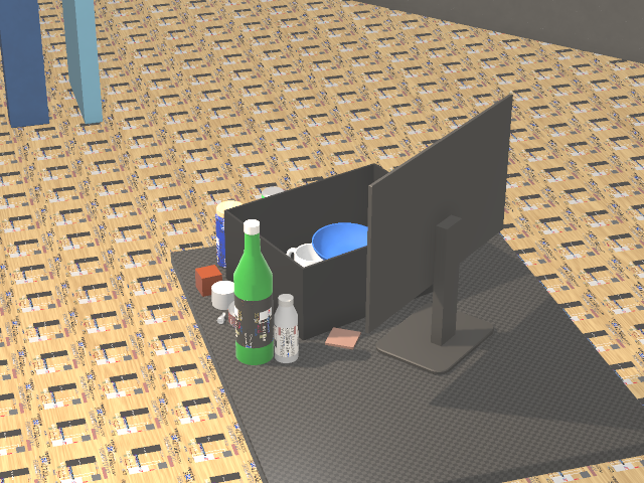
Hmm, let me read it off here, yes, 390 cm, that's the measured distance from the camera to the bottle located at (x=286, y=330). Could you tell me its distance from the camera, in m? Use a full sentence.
In camera coordinates, the bottle located at (x=286, y=330) has a depth of 3.9 metres.
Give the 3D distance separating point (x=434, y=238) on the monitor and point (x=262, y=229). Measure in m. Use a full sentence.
The Euclidean distance from point (x=434, y=238) on the monitor to point (x=262, y=229) measures 0.67 metres.
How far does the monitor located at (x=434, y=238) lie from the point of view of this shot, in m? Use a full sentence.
The monitor located at (x=434, y=238) is at a depth of 3.86 metres.
